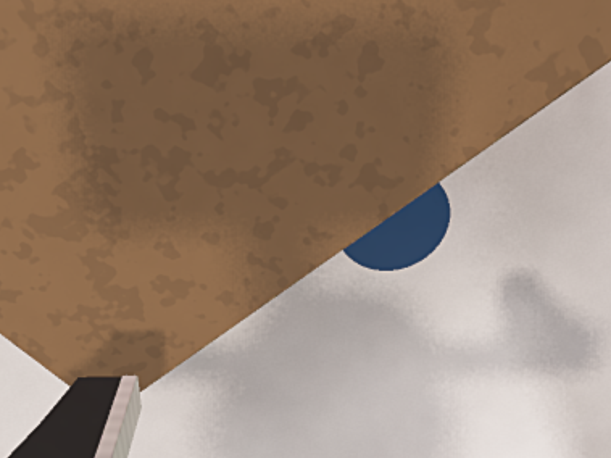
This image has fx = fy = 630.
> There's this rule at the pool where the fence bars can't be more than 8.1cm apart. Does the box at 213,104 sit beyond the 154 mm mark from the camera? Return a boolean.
False
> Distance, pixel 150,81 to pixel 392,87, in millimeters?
About 37 mm.
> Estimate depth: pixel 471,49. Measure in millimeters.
About 96 mm.
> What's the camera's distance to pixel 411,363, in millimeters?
About 192 mm.
